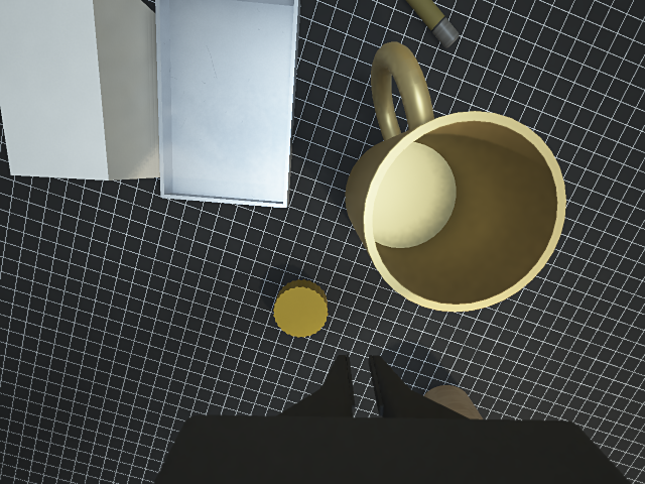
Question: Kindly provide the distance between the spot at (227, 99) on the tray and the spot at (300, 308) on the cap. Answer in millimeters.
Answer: 134 millimetres

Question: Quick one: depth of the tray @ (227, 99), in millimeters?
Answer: 192 millimetres

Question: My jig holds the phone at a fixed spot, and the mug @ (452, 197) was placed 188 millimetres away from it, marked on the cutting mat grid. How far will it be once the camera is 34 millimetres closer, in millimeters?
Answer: 154 millimetres

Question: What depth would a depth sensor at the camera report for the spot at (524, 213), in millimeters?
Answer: 125 millimetres

